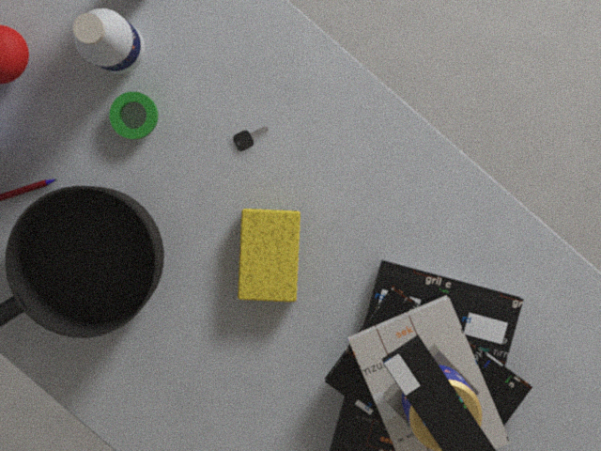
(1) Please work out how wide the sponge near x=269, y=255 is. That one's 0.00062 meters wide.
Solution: About 0.07 meters, going by the photo. Is 0.00062 meters a typo?
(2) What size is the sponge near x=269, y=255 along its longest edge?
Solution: My estimate is 0.1 meters.
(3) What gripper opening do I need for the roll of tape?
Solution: 0.06 meters
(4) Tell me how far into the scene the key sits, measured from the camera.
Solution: Close to 1.57 meters.
